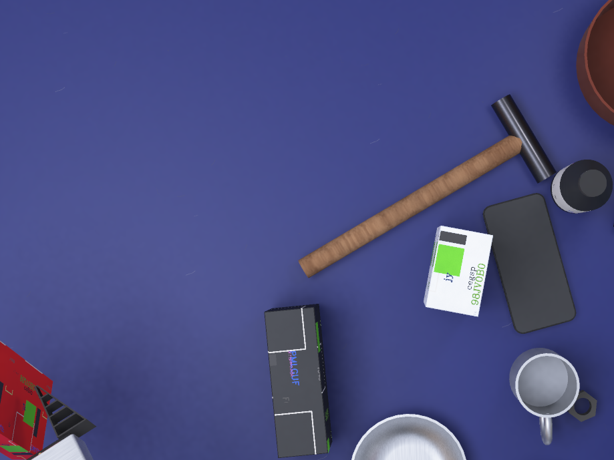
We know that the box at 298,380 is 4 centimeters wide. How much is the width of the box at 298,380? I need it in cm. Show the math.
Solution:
Real span = 4.0 cm (from the question)
There's nothing to calculate: the width is 4.0 cm.
